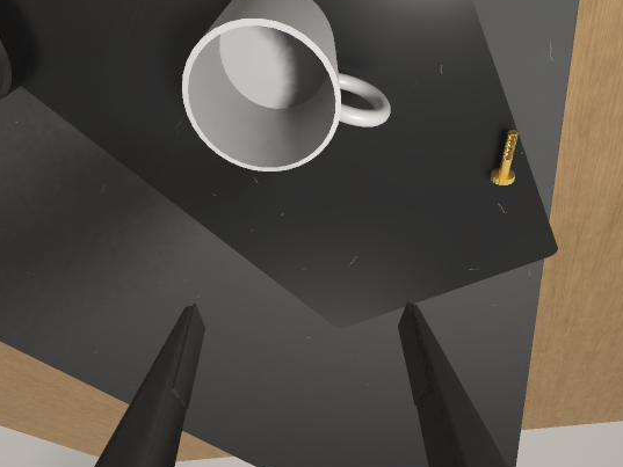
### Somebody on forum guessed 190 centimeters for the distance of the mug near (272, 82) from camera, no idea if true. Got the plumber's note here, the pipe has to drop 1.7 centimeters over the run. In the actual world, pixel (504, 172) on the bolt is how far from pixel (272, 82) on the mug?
Somewhere around 21 centimeters.

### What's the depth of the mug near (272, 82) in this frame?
Approximately 25.4 centimeters.

